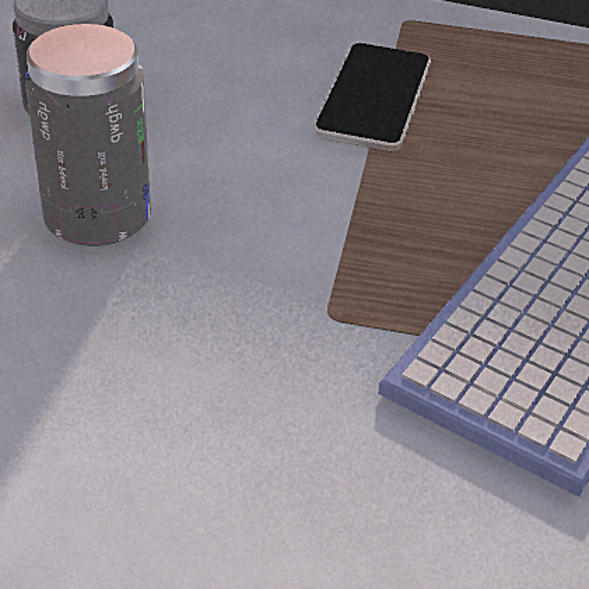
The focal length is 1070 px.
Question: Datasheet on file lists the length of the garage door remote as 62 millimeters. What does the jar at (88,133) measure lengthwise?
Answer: 149 millimeters.

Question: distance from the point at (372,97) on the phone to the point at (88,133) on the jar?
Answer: 295 millimeters.

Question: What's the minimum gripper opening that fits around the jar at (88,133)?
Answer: 73 millimeters.

